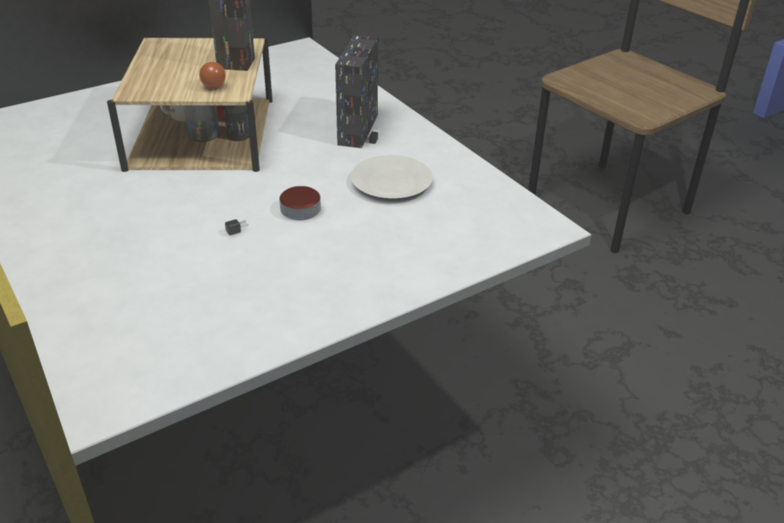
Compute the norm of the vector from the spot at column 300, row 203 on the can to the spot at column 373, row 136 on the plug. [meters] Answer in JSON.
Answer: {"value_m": 0.34}
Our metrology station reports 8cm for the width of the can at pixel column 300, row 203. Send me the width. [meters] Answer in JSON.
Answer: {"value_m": 0.08}
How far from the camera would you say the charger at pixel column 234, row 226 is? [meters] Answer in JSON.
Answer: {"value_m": 1.58}
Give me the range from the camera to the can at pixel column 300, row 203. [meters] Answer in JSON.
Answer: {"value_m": 1.63}
